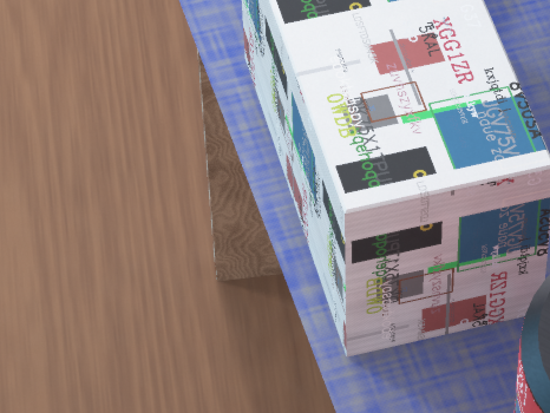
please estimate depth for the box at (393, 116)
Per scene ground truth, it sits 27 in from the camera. 27 in.
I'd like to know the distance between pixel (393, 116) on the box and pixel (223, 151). About 33.7 in.
